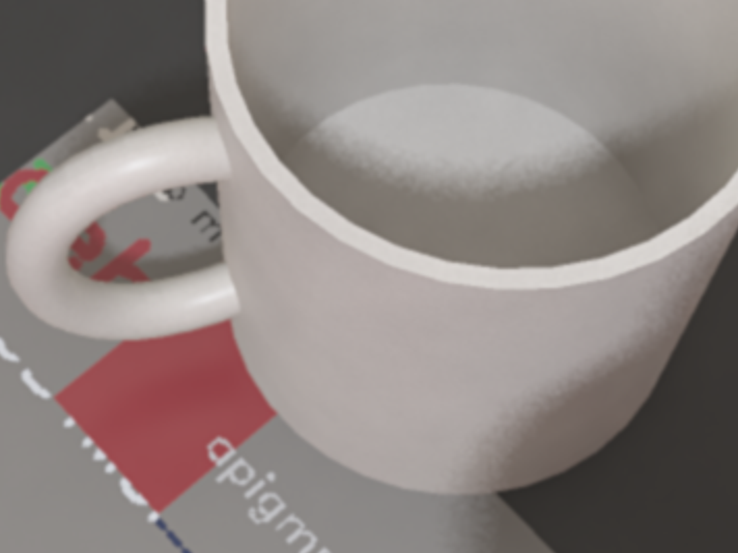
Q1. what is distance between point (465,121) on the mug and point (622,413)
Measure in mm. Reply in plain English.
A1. Somewhere around 71 mm.

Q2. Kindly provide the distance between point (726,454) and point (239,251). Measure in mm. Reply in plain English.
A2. About 106 mm.

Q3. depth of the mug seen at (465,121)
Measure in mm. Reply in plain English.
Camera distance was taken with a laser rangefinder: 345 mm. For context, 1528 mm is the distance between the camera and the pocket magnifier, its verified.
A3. Depth: 345 mm.

